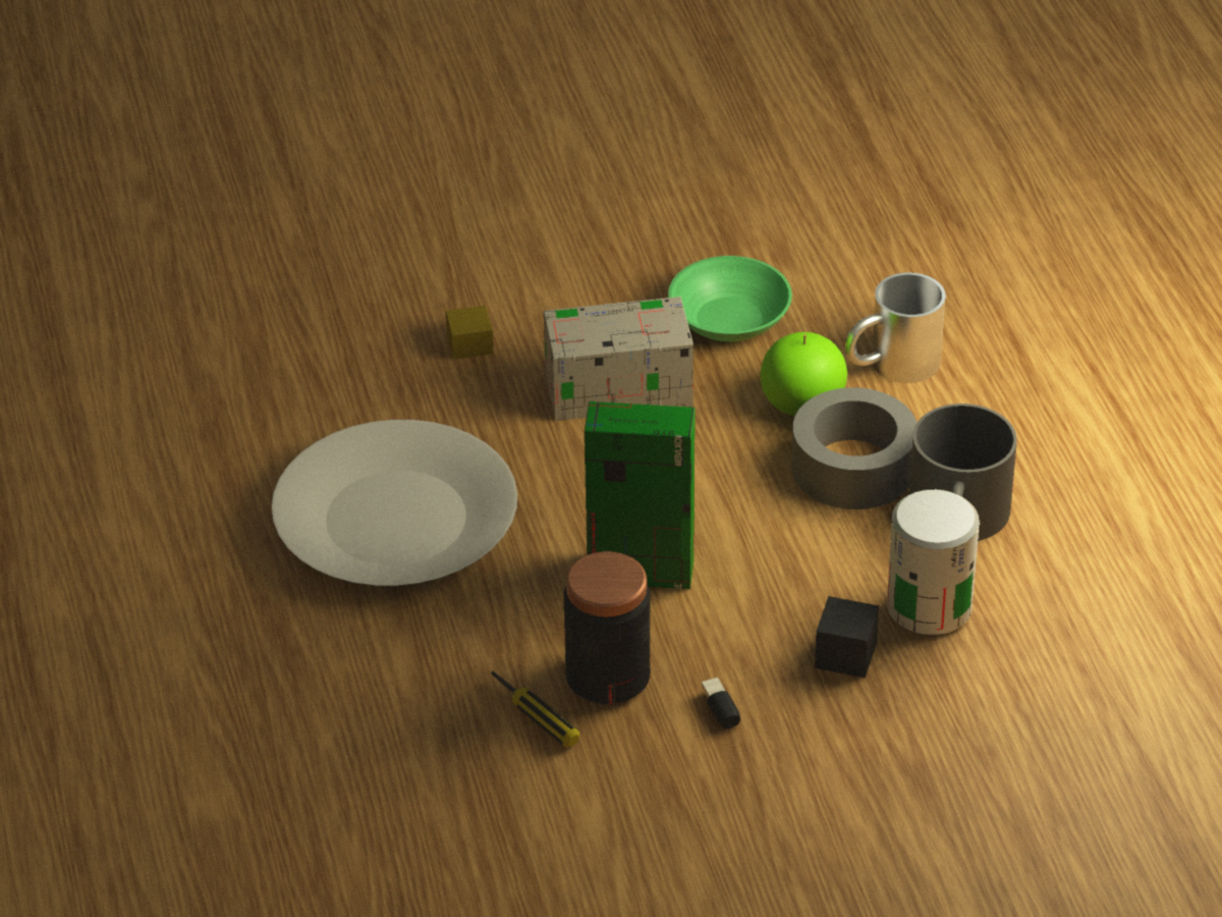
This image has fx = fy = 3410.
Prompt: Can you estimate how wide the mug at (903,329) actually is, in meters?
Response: 0.08 m

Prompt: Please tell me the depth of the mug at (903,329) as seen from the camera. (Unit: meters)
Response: 3.16 m

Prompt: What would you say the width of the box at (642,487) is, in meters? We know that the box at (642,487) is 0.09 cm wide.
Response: Roughly 0.09 m. The 0.09 cm figure must have the wrong number or unit.

